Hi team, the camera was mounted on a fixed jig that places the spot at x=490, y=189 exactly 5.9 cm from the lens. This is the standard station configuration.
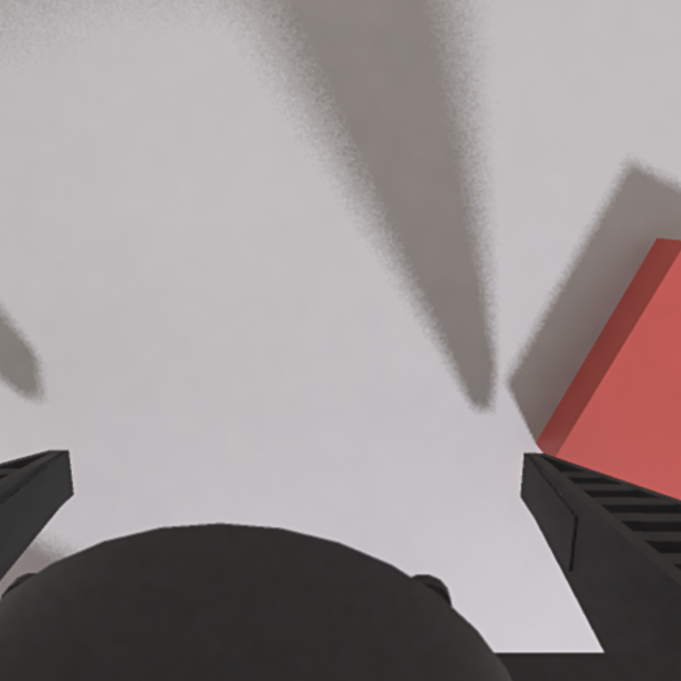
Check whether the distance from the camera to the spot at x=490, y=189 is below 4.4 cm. no
